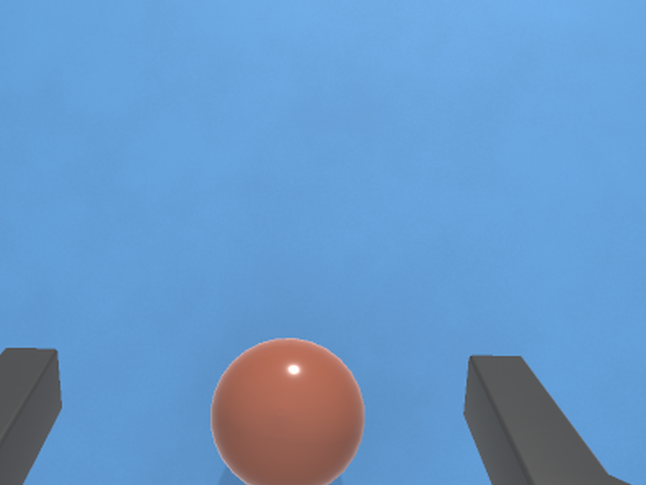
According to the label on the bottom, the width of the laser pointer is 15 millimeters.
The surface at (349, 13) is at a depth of 283 millimeters.
